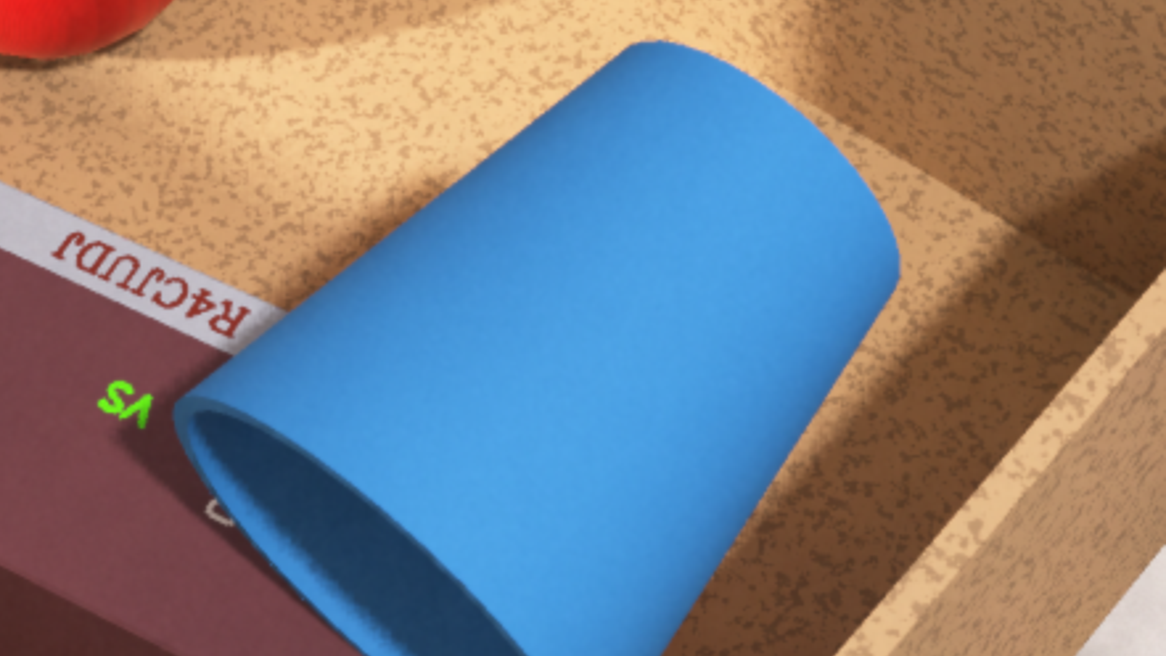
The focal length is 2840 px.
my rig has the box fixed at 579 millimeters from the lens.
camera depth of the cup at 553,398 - 482 millimeters
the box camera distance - 579 millimeters
